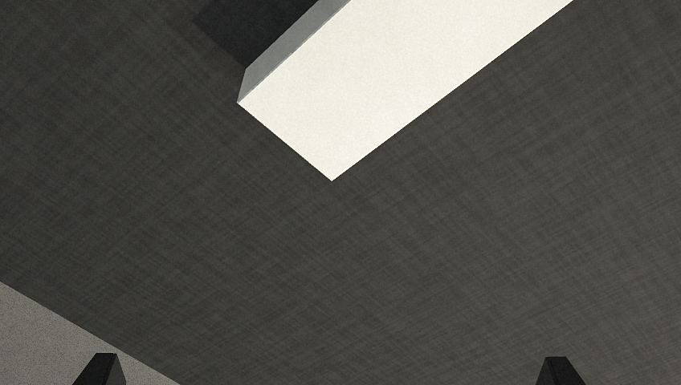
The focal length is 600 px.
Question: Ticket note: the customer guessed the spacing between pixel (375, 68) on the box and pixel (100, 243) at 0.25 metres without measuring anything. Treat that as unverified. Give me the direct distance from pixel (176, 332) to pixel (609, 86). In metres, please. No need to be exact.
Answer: It comes to 0.43 metres.

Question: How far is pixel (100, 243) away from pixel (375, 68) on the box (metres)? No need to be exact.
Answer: 0.29 metres or so.

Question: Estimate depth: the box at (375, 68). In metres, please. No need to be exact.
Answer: The camera is 0.35 metres from the box at (375, 68).

